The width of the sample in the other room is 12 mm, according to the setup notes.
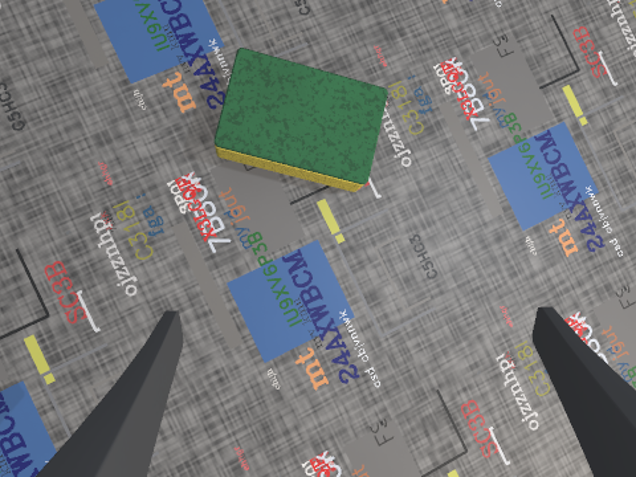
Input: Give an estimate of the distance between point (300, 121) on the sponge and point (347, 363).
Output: From point (300, 121) on the sponge to point (347, 363) it is 157 mm.
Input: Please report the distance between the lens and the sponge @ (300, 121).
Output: The depth of the sponge @ (300, 121) is 333 mm.
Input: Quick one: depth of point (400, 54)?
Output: Measured from the camera, point (400, 54) is 381 mm away.
